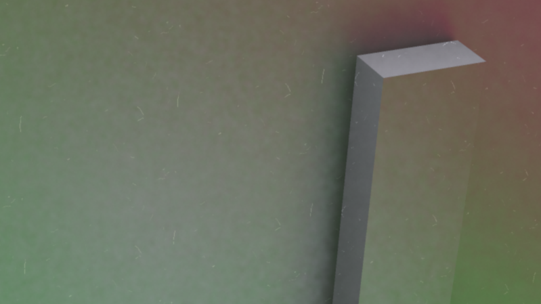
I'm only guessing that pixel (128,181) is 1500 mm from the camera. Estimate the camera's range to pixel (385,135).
Pixel (385,135) sits 667 mm from the camera.
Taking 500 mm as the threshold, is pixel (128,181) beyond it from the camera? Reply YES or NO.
YES
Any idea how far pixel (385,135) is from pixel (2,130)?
The segment joining pixel (385,135) and pixel (2,130) has a length of 177 mm.
